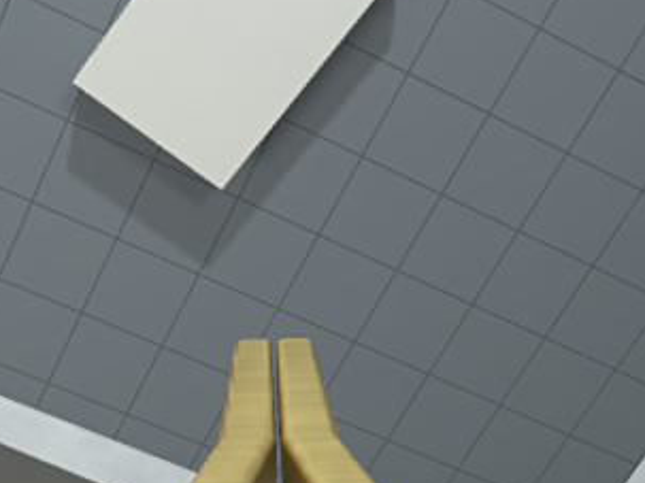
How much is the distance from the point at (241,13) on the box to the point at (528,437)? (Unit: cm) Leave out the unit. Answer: 26.9
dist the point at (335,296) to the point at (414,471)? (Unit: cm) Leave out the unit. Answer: 11
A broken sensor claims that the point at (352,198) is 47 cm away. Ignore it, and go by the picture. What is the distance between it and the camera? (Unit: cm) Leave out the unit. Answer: 45.6
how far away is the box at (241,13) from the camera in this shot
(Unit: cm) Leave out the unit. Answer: 38.4
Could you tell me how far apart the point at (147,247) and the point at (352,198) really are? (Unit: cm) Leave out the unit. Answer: 9.8
